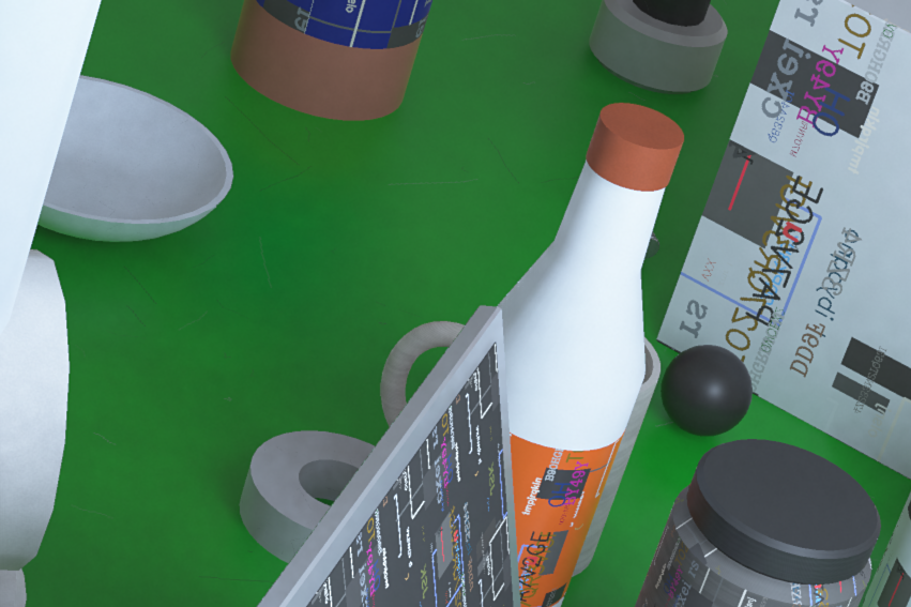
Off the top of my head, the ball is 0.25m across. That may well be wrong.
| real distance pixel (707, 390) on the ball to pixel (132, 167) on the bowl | 0.28m |
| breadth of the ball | 0.04m |
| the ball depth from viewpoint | 1.32m |
